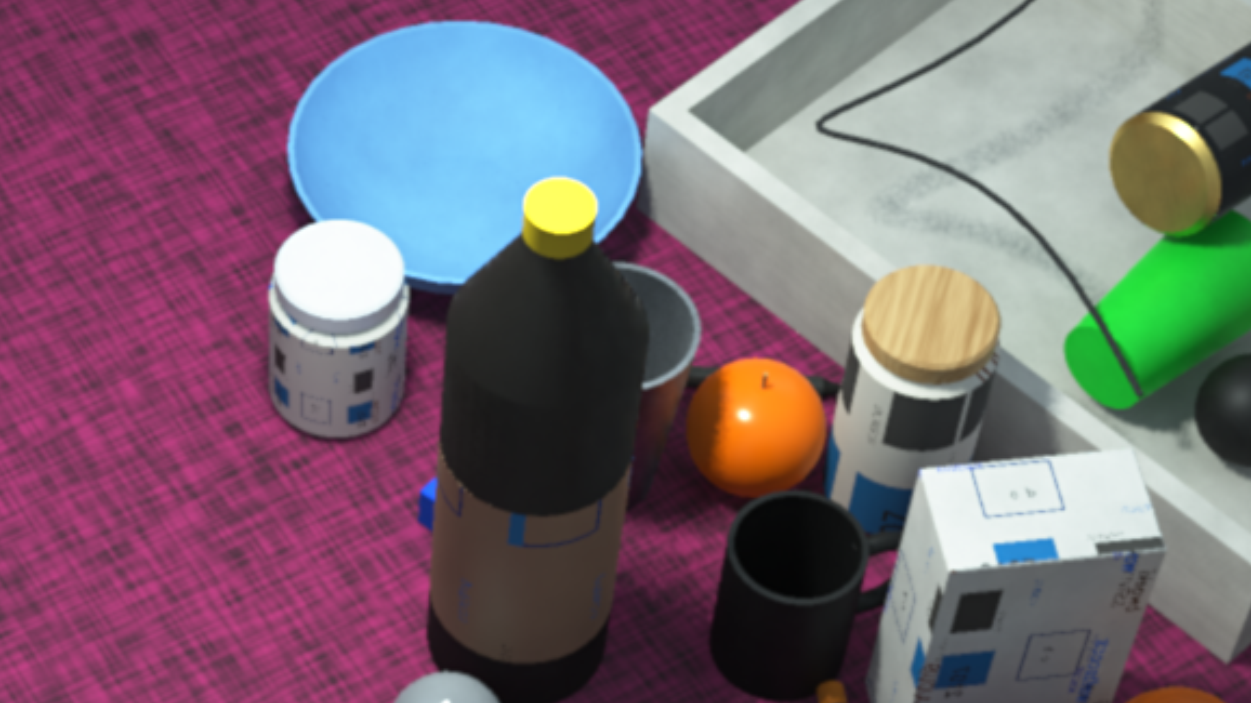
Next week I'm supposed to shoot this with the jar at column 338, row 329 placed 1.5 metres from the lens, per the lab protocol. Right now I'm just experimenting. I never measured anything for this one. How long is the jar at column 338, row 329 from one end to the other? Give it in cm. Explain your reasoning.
Distance from the camera ~ 173.4 cm
Endpoints: (338, 221), (338, 435)
Apparent size = 435 - 221 = 214 px
Focal length ~ 3480 px
True size = distance from the camera * apparent size / focal length = 173.4 * 214 / 3480 = 10.7 cm
